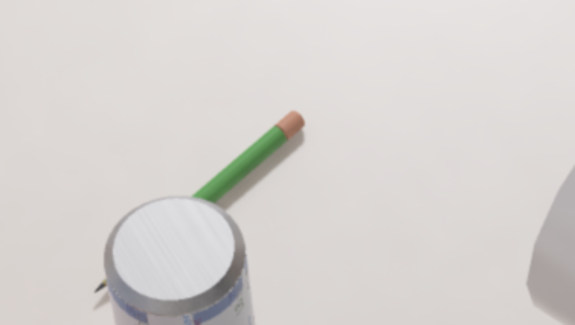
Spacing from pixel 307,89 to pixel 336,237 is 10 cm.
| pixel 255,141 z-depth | 161.5 cm |
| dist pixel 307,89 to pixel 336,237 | 10 cm |
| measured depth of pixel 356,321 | 155.5 cm |
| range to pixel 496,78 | 164.1 cm |
